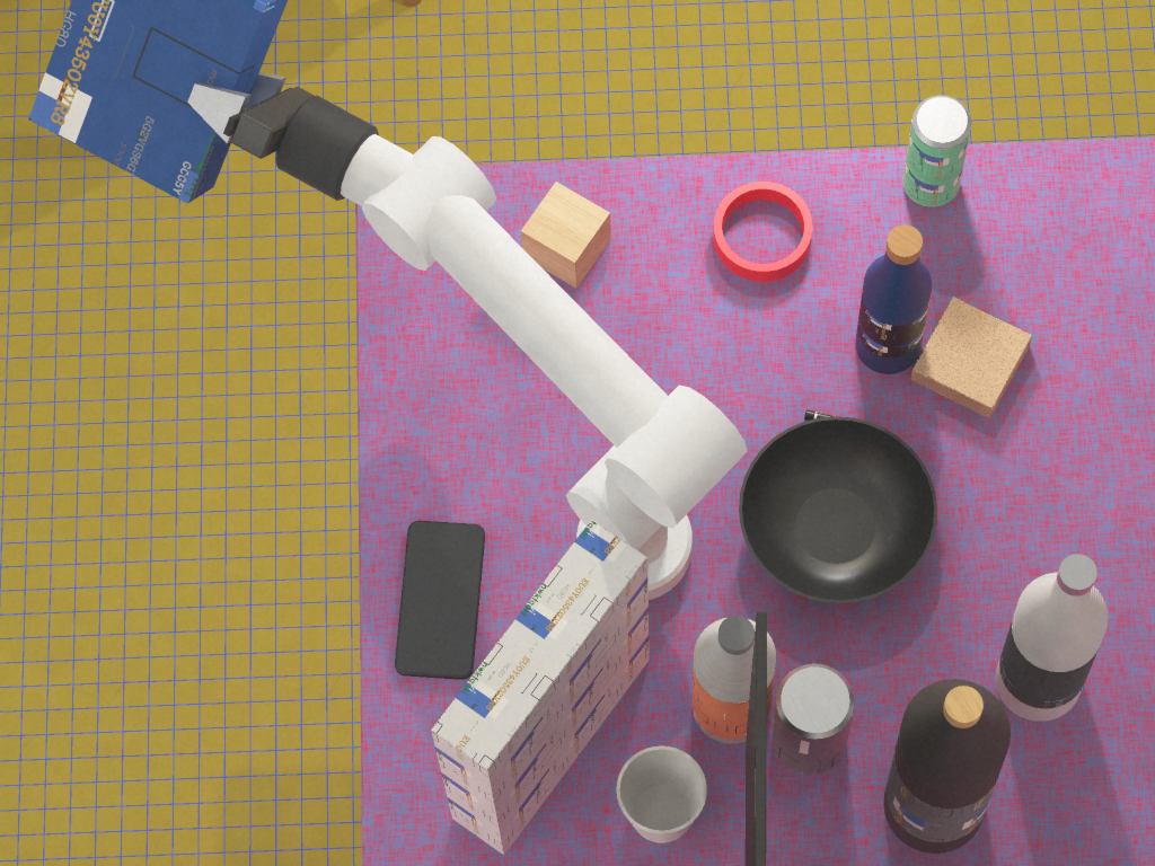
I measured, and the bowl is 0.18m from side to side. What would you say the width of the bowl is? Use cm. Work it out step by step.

Real size = 18.0 cm (from the question)
So the width is 18.0 cm.
